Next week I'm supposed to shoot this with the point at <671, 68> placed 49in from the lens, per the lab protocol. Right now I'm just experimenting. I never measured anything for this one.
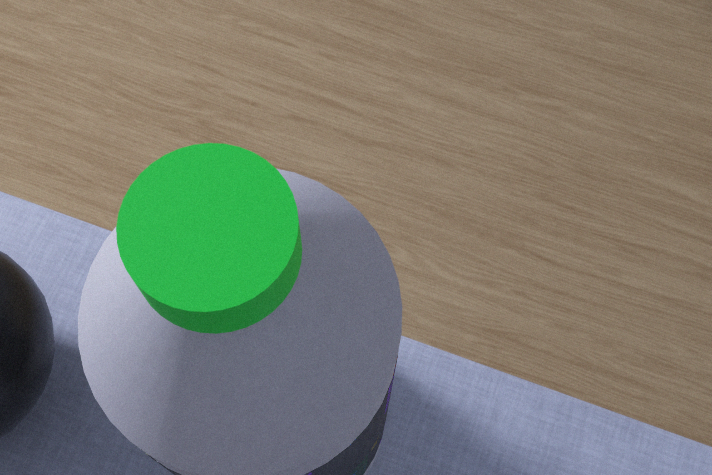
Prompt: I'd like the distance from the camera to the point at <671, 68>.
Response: 51.5in

